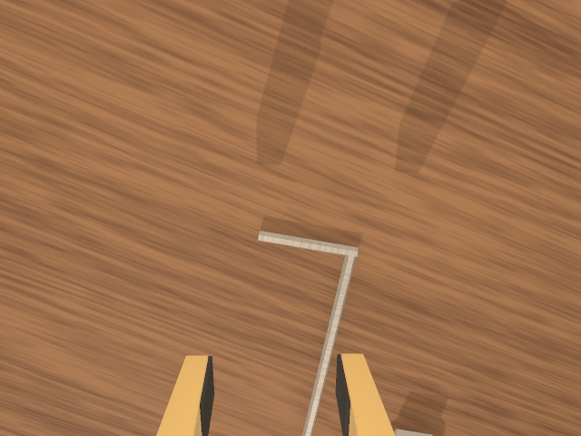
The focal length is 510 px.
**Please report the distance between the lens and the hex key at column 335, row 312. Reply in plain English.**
The camera is 0.146 m from the hex key at column 335, row 312.

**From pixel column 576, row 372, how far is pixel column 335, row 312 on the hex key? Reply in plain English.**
They're about 0.076 m apart.

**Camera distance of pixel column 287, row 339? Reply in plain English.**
I'd estimate 0.152 m.

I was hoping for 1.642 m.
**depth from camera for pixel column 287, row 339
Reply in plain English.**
About 0.152 m.

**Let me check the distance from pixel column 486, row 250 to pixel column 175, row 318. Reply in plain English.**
Estimated: 0.09 m.

